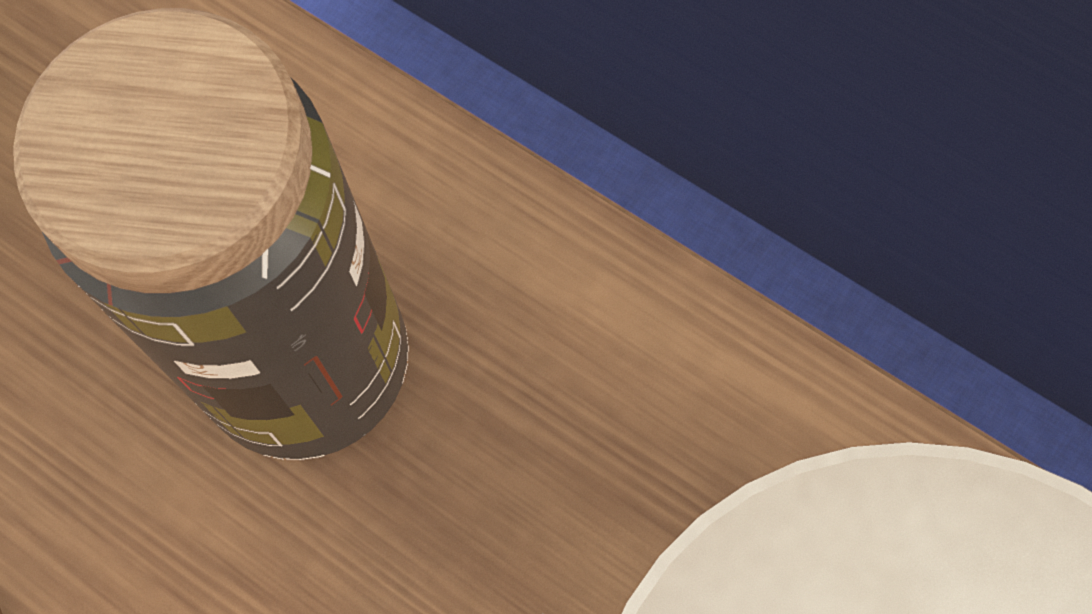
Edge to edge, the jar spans 2.2 inches.
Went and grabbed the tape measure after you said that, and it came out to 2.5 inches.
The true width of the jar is 2.5 inches.
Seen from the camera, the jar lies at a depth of 11.7 inches.
